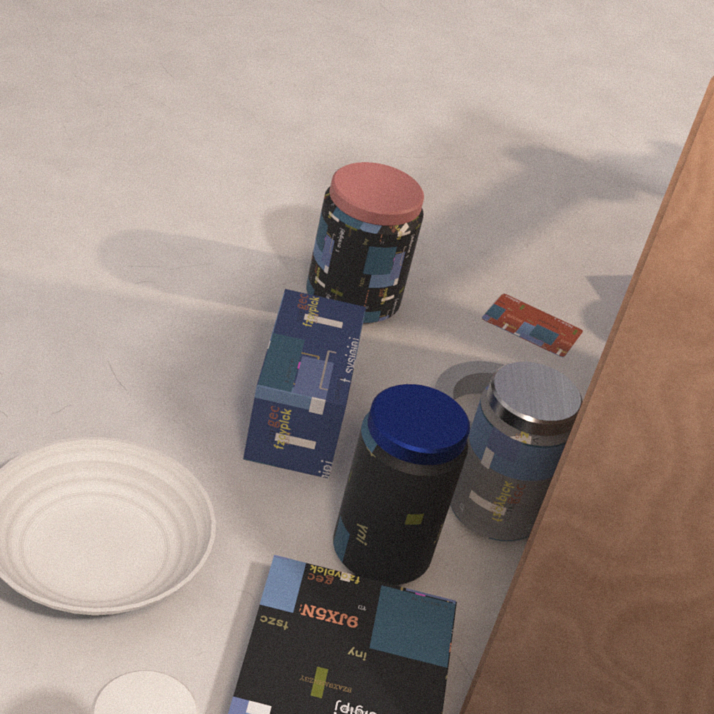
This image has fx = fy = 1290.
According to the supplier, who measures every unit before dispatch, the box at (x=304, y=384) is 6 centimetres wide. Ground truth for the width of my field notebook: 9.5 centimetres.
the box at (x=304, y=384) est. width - 6 centimetres
